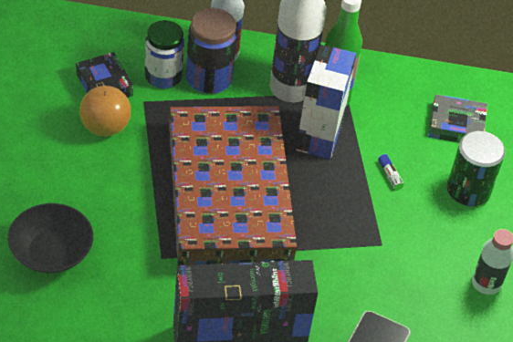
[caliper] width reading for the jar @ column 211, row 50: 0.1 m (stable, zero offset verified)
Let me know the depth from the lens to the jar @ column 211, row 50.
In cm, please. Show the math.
Actual span = 10.0 cm (given)
Edges: (187, 49), (234, 52)
Span in the image = √((234 − 187)² + (52 − 49)²) = 47 px
Focal length ≈ 1370 px
Depth = focal length × actual span ÷ span in the image = 1370 × 10.0 ÷ 47 = 291.5 cm
